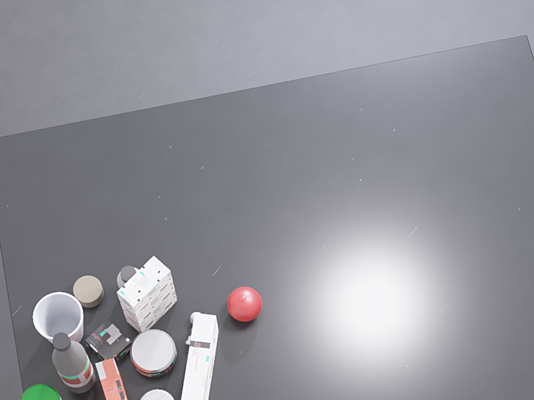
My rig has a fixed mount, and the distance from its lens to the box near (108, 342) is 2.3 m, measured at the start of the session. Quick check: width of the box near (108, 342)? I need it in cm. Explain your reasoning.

Depth ≈ 230.0 cm, as given
Edge pixels: (96, 330), (122, 357)
Span in pixels = √((122 - 96)² + (357 - 330)²) = 37 px
Focal length ≈ 1490 px
Real span = depth × span in pixels / focal length = 230.0 × 37 / 1490 = 5.7 cm
